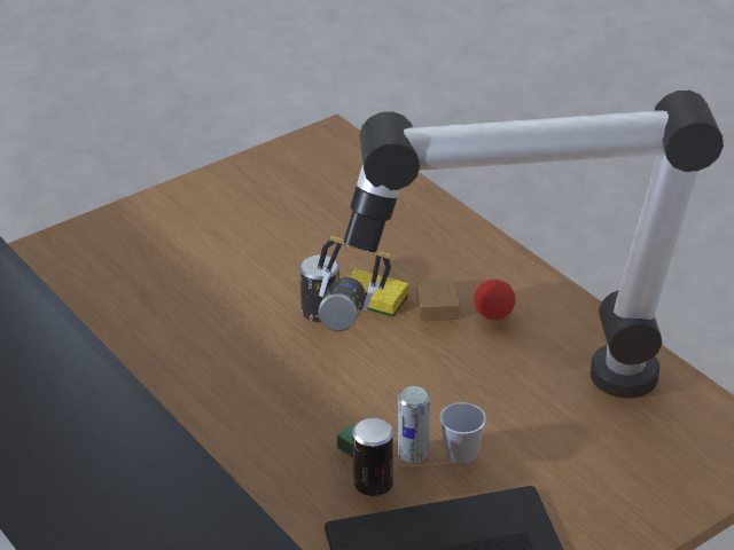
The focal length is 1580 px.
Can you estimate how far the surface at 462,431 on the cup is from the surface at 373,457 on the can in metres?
approx. 0.21 m
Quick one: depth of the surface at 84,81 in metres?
approx. 4.96 m
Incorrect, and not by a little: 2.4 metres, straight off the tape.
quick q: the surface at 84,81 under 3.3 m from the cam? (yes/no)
yes
